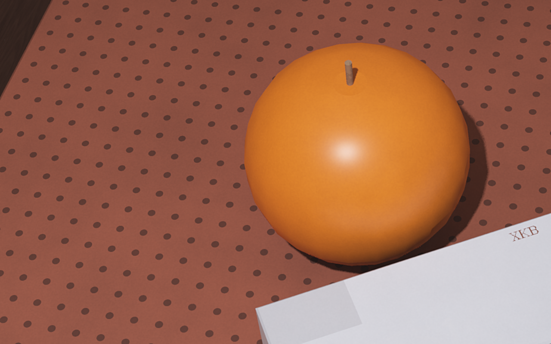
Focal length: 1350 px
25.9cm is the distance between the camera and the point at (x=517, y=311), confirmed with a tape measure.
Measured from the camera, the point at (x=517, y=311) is 25.9cm away.
